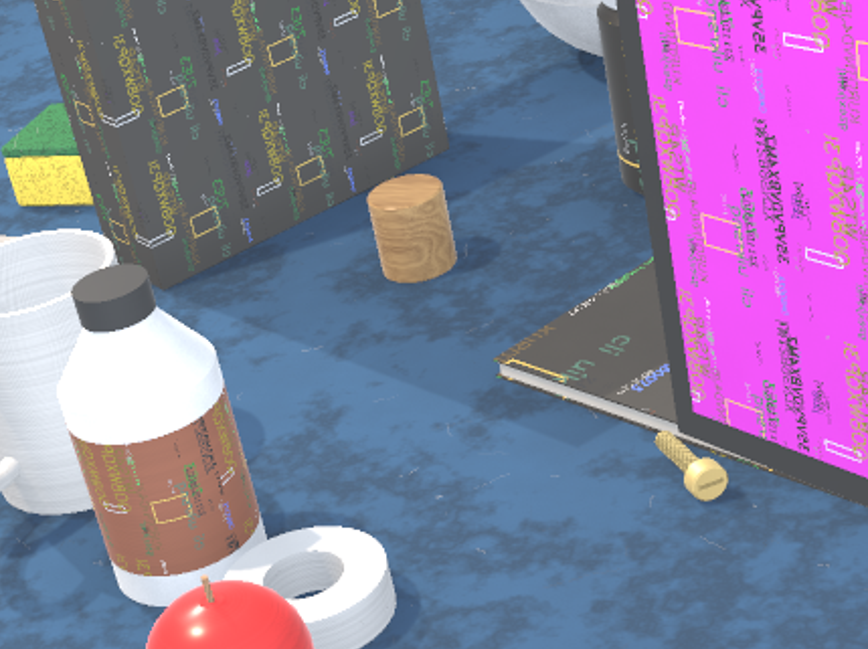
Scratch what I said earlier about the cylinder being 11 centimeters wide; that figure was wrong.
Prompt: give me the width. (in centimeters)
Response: 3.5

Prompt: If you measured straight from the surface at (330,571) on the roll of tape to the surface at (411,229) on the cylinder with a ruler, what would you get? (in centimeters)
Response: 25.5

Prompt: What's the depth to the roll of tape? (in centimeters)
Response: 82.3

